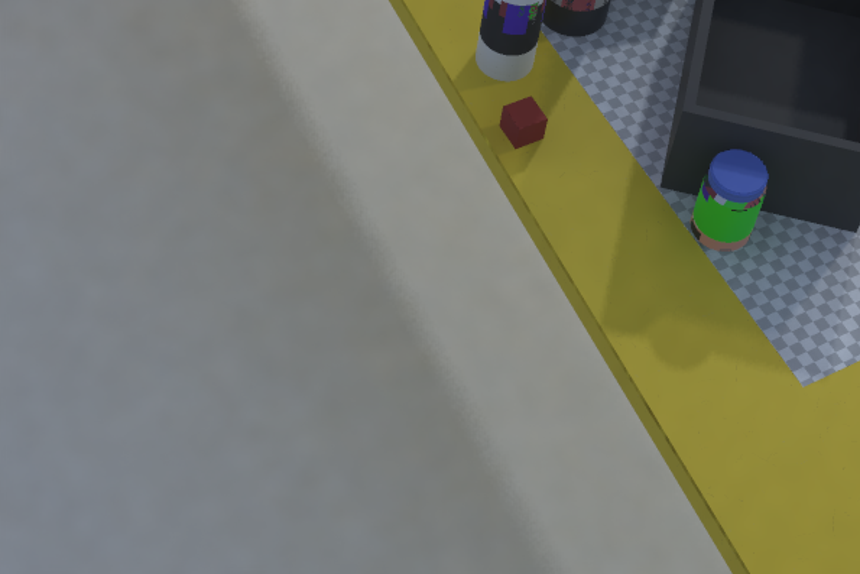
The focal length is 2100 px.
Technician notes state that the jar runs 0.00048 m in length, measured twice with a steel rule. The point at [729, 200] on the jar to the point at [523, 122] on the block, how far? 0.23 m
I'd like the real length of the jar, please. That 0.00048 m doesn't fit this picture. I'd estimate 0.1 m.
